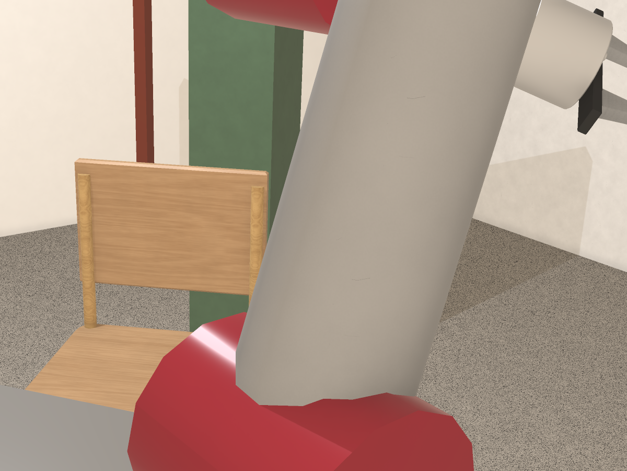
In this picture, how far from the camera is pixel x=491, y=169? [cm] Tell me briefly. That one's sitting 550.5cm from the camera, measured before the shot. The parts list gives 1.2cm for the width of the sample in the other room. In camera coordinates, pixel x=491, y=169 has a depth of 550.5cm.
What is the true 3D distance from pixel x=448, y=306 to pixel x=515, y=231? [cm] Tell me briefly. The vector from pixel x=448, y=306 to pixel x=515, y=231 has a length of 130.6cm.
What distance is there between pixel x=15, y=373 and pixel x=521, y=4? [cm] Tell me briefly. The segment joining pixel x=15, y=373 and pixel x=521, y=4 has a length of 339cm.
